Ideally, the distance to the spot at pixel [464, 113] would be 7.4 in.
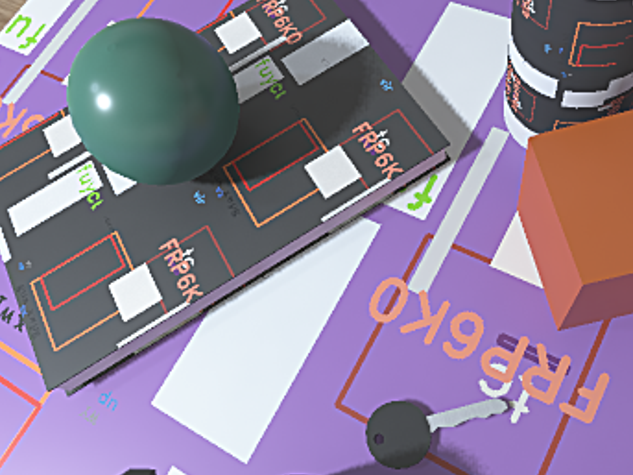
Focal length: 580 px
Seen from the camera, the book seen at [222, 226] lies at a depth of 10.1 in.
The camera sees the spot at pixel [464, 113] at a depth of 10.5 in.
